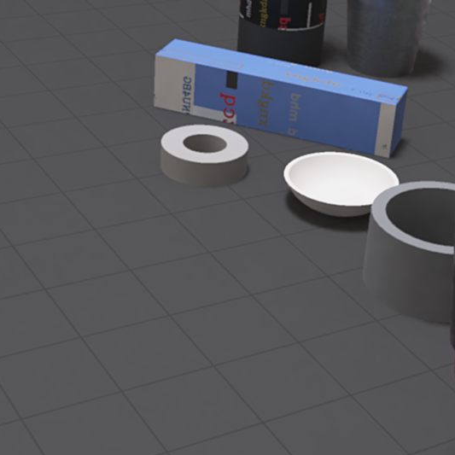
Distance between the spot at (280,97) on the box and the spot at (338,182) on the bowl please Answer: approx. 9.8 cm
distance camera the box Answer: approx. 92.8 cm
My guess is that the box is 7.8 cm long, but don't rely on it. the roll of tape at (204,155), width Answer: approx. 6.1 cm
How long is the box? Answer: approx. 19.9 cm
